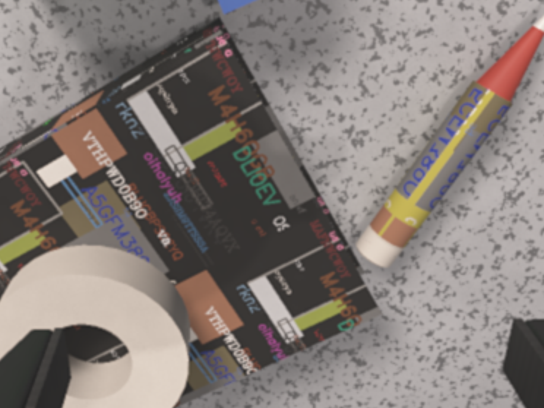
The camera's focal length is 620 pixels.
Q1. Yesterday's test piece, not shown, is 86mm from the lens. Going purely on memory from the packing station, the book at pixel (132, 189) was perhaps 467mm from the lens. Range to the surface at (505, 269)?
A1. 262mm

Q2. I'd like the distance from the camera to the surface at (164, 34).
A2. 209mm

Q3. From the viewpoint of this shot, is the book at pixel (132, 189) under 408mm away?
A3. yes

